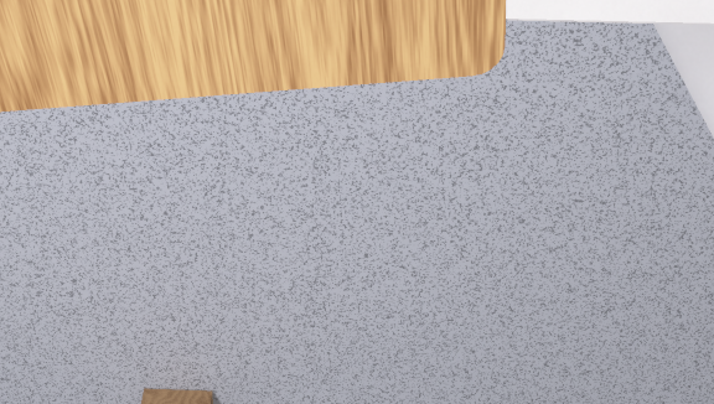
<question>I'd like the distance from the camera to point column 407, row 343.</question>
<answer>191 centimetres</answer>
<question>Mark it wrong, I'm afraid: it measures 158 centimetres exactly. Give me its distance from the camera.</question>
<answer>158 centimetres</answer>
